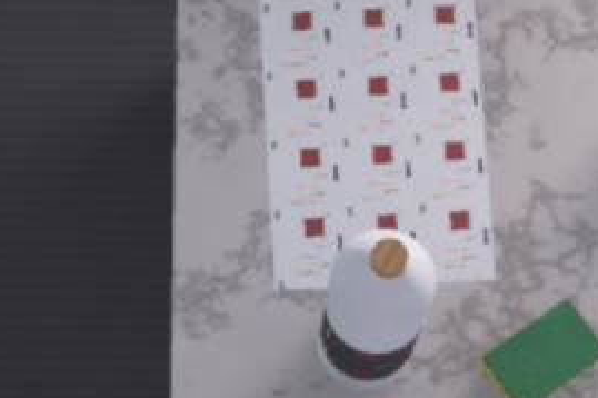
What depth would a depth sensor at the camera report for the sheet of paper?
1.9m.
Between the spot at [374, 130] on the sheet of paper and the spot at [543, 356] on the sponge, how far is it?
0.28m.
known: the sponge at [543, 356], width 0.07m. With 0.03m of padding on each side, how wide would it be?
0.13m.
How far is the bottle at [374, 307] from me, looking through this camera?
1.69m.
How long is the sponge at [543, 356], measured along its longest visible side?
0.11m.
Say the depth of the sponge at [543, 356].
1.94m.
